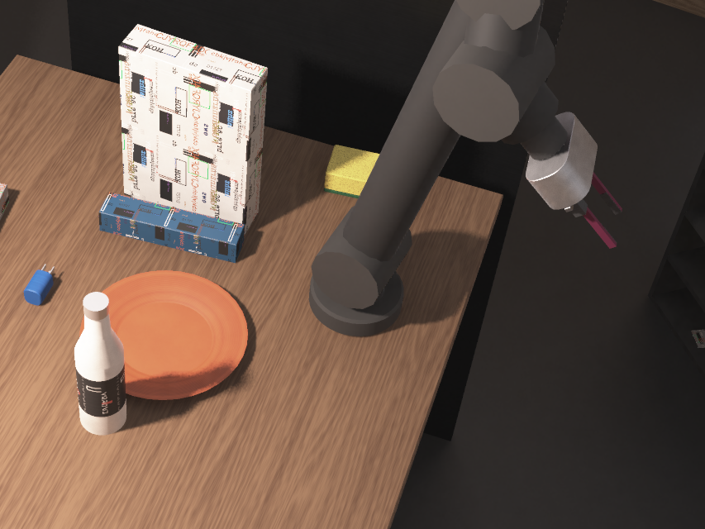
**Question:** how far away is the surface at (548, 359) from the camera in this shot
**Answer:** Roughly 10.3 ft from the viewpoint.

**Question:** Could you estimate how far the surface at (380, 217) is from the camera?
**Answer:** Depth: 5.7 ft.

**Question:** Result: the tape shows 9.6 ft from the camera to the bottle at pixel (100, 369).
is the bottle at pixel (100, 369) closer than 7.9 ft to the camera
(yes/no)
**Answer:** No

